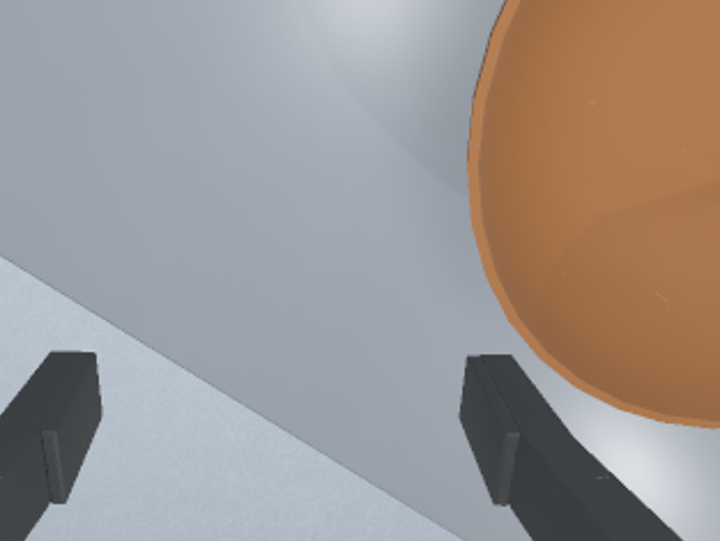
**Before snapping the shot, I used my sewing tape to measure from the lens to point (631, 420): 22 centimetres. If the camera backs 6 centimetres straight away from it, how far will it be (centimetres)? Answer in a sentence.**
That comes to 28 centimetres.

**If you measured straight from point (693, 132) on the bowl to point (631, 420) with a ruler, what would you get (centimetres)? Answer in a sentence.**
It comes to 9 centimetres.

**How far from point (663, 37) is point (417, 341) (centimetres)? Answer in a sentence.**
I get 10 centimetres.

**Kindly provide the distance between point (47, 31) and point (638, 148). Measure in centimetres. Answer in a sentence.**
It comes to 14 centimetres.

